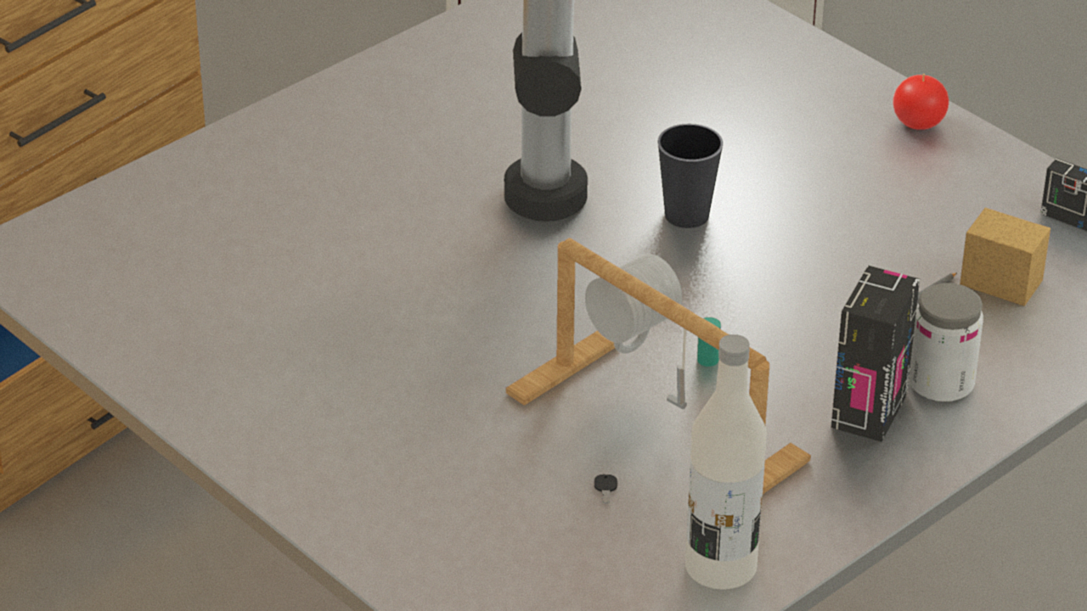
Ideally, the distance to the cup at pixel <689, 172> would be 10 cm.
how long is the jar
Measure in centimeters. 13 cm
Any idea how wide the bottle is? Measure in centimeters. 7 cm
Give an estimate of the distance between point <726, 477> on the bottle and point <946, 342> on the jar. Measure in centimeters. 40 cm
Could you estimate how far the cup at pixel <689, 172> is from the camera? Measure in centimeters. 344 cm
